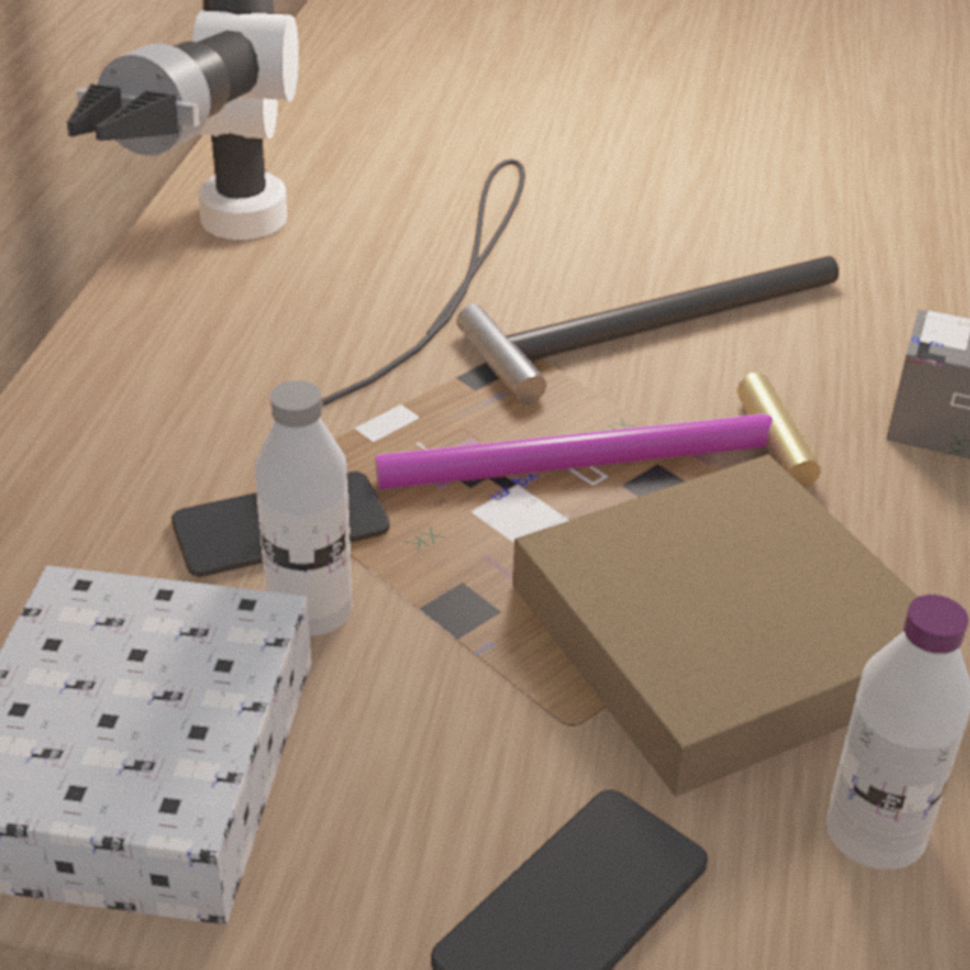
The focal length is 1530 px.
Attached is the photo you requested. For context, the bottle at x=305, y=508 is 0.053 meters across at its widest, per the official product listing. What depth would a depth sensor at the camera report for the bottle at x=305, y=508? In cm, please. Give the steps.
Actual span ≈ 5.3 cm (your figure)
Edges: (260, 511), (347, 504)
Apparent span = √((347 − 260)² + (511 − 504)²) = 87 px
Depth = focal length × actual span ÷ apparent span = 1530 × 5.3 ÷ 87 = 93.2 cm
